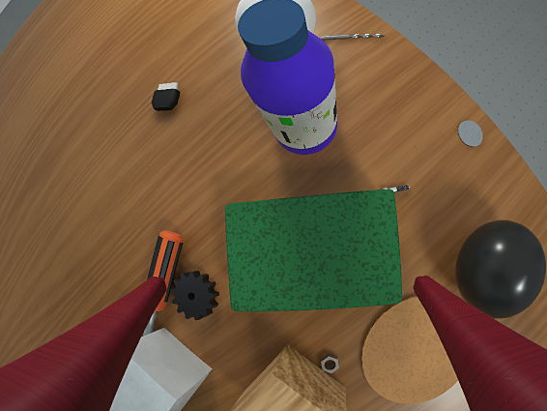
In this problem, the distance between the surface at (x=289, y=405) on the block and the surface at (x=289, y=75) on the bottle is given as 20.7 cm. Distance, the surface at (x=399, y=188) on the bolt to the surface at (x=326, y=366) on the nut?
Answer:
16.6 cm
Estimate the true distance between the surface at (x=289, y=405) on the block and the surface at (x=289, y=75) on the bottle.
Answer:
20.7 cm
